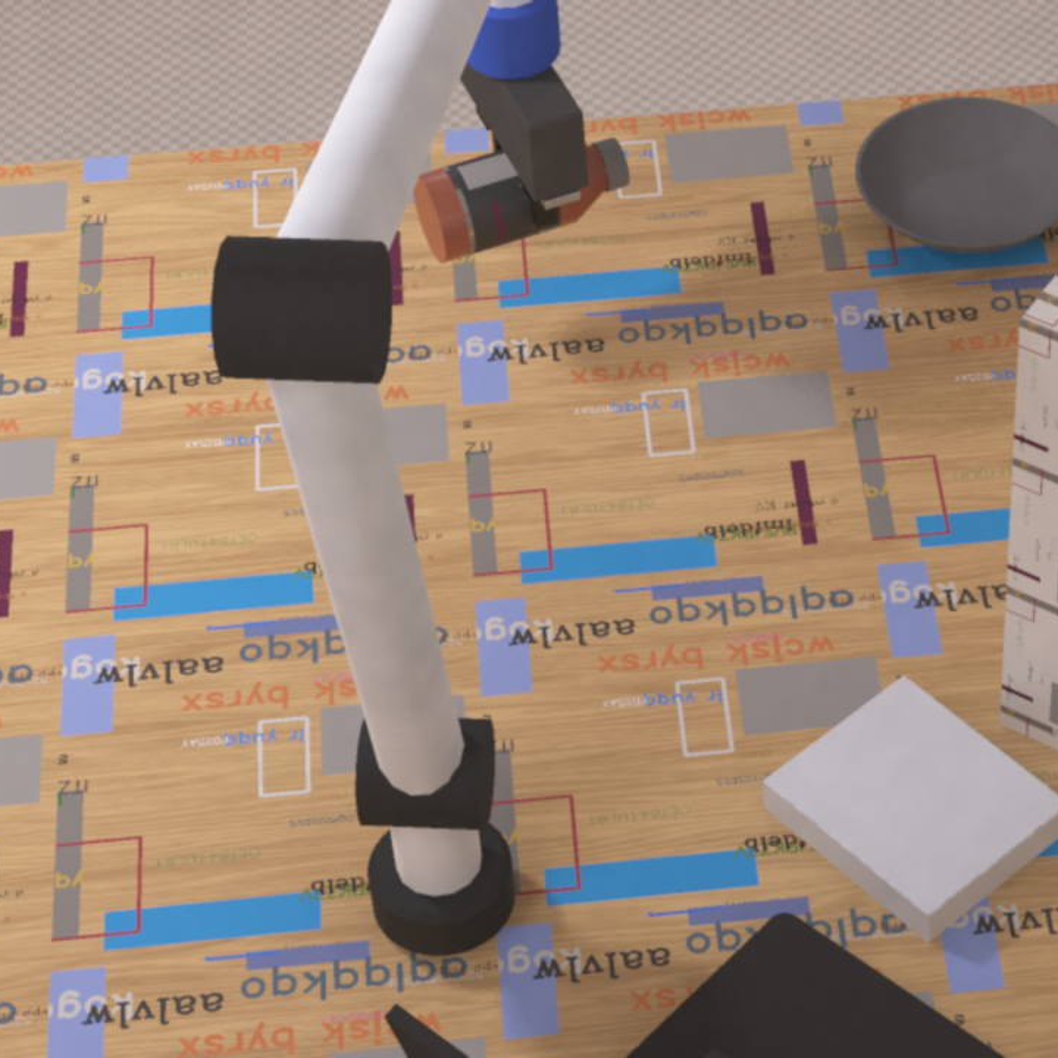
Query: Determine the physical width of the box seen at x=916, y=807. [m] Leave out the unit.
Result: 0.13
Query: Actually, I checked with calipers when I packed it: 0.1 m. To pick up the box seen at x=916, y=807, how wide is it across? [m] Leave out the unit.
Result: 0.1
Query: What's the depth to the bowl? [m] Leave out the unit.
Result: 1.71
